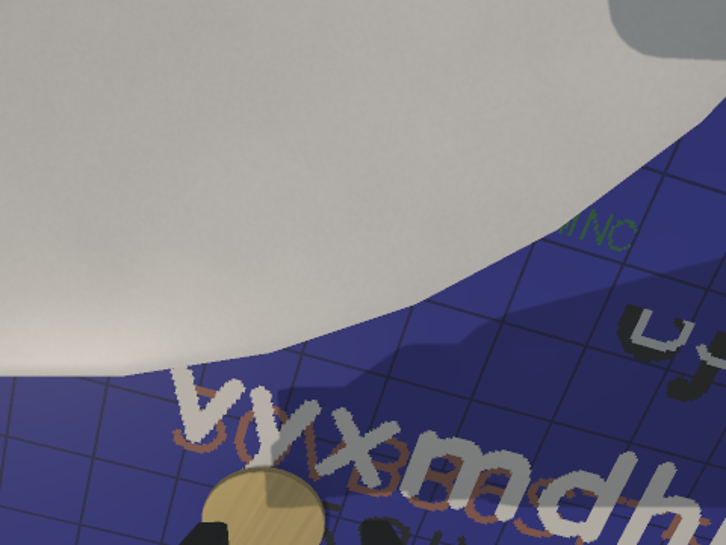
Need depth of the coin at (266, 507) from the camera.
approximately 123 mm

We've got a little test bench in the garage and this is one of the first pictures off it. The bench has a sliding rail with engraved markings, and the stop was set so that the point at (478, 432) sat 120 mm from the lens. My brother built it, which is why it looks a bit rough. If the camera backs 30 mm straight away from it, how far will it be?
150 mm

